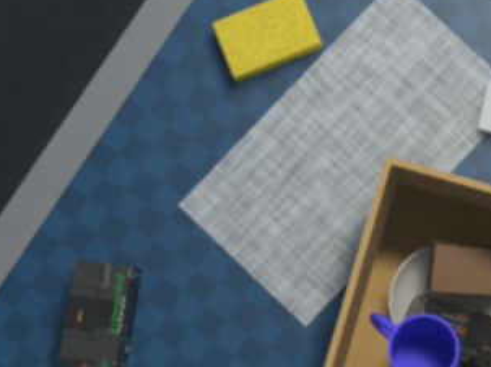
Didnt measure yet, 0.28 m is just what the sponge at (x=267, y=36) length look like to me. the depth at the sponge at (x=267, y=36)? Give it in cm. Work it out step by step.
Physical size ≈ 11.1 cm
Edges: (225, 53), (311, 18)
Size in the image = √((311 - 225)² + (53 - 18)²) = 93 px
Focal length ≈ 1710 px
Depth = focal length · physical size / size in the image = 1710 · 11.1 / 93 = 204.1 cm
